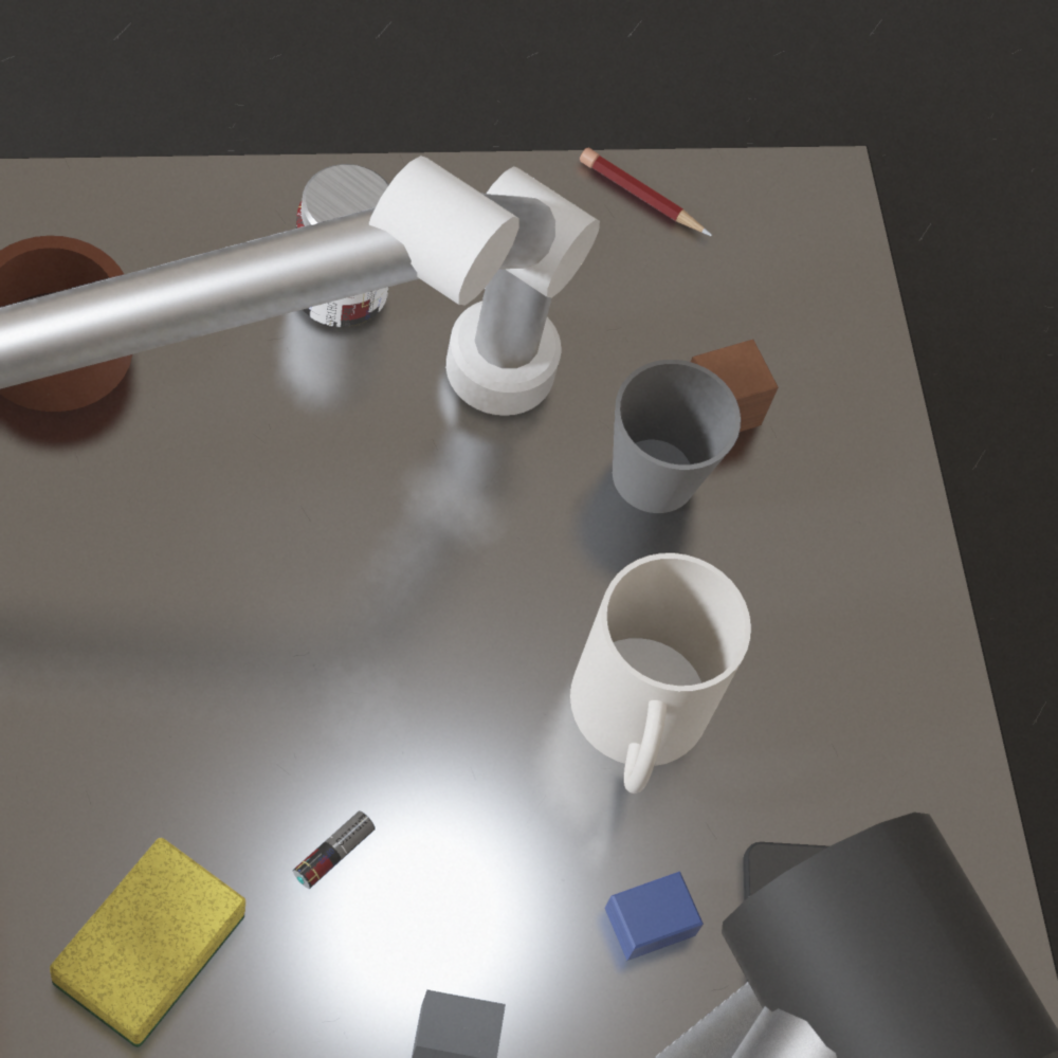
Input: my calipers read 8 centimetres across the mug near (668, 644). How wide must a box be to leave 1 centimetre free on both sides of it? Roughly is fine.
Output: It works out to 10 centimetres.
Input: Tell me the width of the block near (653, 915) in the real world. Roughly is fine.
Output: 5 centimetres wide.
